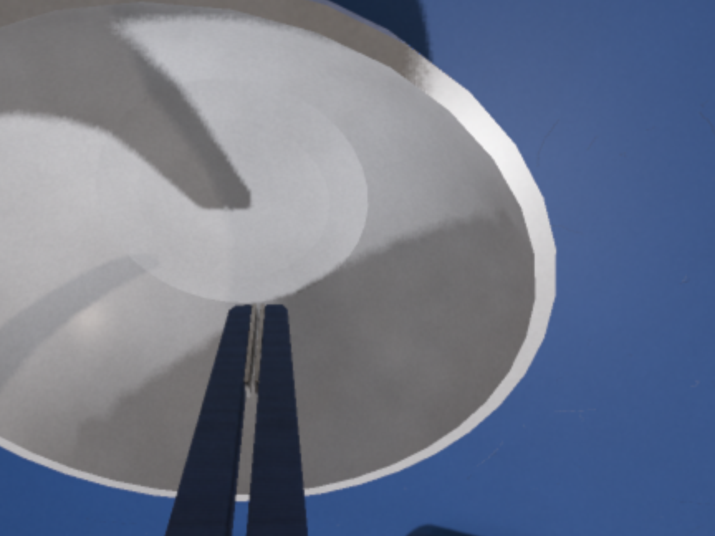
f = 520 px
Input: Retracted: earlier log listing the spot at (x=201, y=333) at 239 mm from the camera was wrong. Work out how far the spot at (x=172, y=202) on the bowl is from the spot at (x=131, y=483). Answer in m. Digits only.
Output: 0.063
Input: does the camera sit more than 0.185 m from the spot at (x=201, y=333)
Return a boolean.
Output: false
